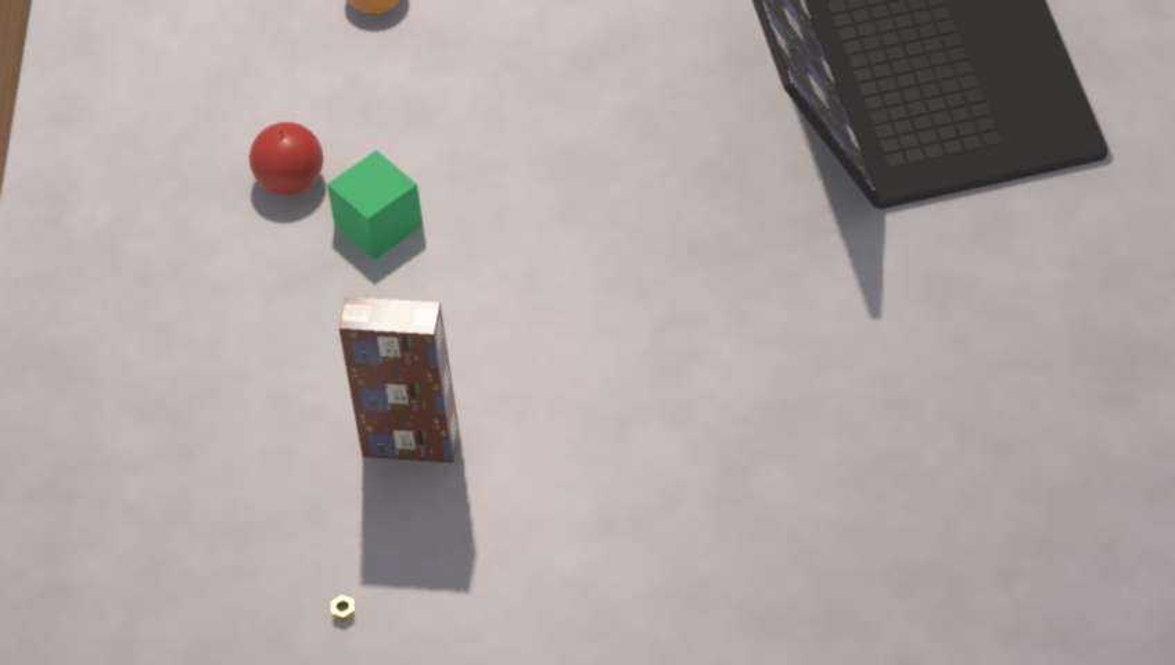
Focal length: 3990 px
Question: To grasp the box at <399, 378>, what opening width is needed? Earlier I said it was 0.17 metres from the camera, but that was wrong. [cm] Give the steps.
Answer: Distance from the camera ≈ 355.1 cm
Edges: (350, 386), (450, 372)
Size in pixels = √((450 − 350)² + (386 − 372)²) = 101 px
True size = distance from the camera × size in pixels / focal length = 355.1 × 101 / 3990 = 9.0 cm
